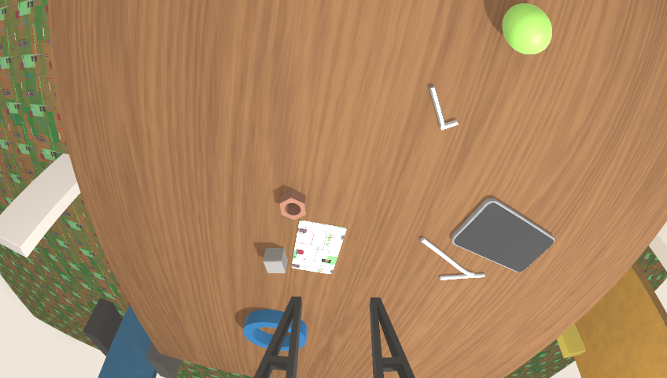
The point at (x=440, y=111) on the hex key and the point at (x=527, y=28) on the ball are 0.107 m apart.
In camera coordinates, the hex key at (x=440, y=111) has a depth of 0.255 m.
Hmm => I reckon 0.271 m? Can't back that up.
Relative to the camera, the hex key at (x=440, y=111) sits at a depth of 0.255 m.
